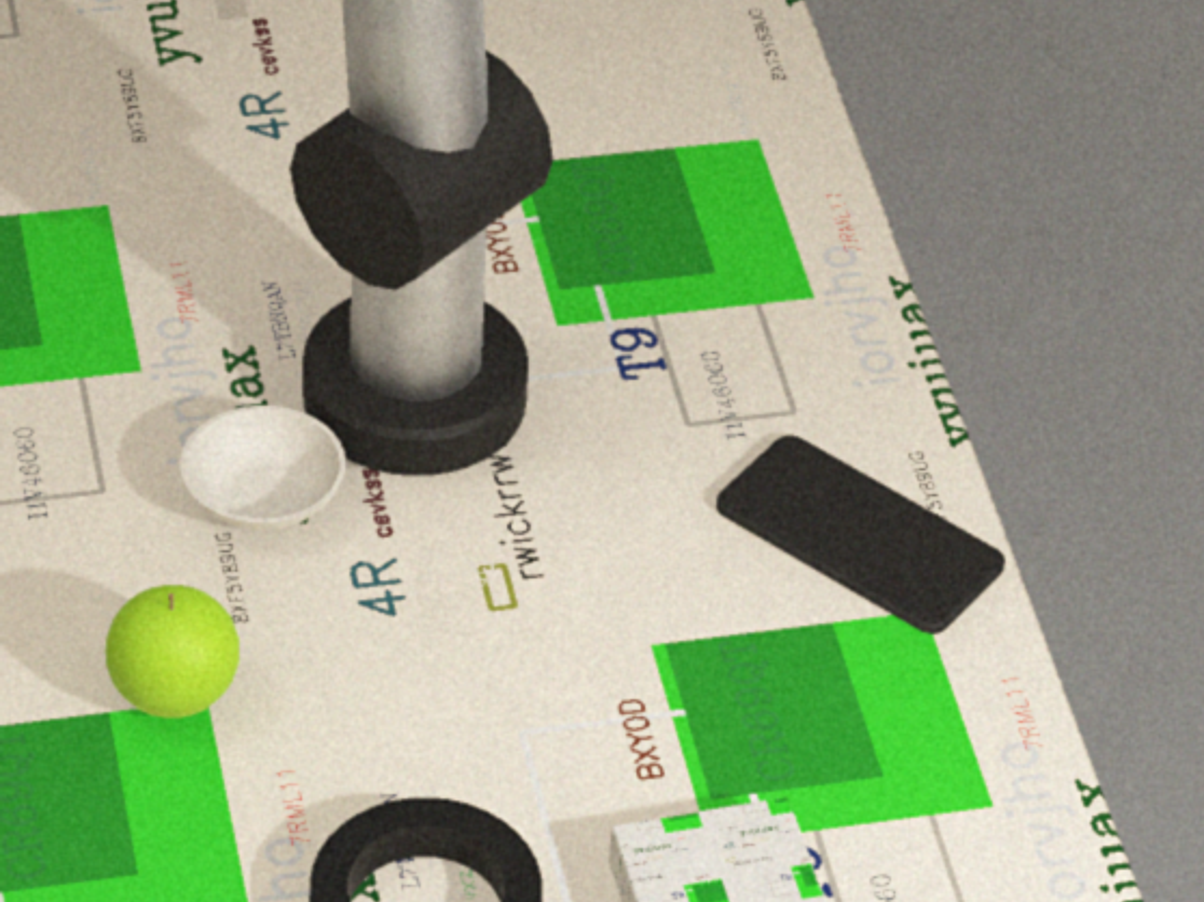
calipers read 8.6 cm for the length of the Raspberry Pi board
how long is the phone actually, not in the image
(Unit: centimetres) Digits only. 15
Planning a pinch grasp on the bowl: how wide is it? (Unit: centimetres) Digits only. 9
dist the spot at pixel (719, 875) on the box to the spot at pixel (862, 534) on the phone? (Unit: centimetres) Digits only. 27
